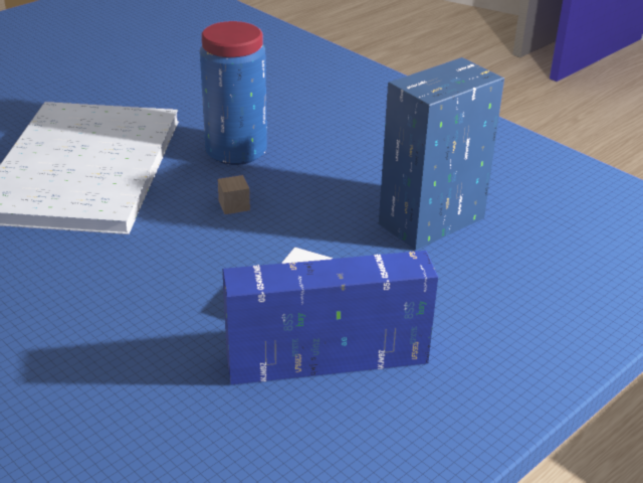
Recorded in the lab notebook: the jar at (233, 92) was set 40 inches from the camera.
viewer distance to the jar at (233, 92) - 40 inches
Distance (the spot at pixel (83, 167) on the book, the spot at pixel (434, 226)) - 15.3 inches
